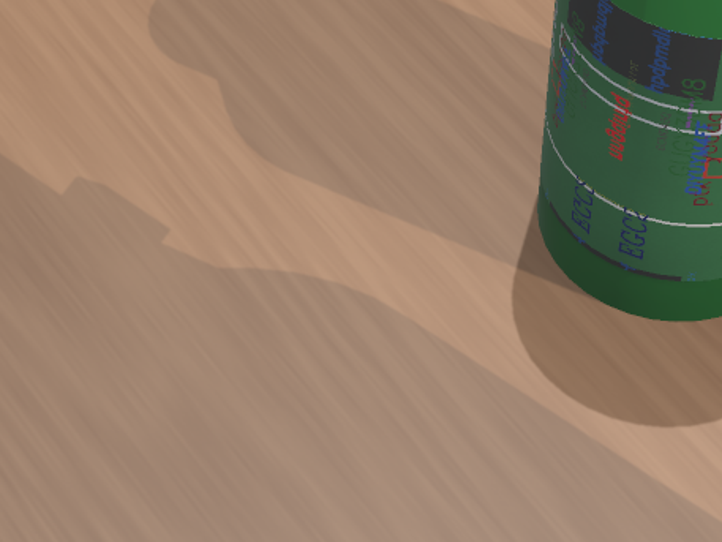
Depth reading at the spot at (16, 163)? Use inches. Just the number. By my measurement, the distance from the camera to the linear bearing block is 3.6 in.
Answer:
20
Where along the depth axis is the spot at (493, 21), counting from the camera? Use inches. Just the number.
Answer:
21.1
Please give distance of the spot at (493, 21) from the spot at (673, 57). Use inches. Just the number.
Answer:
4.9
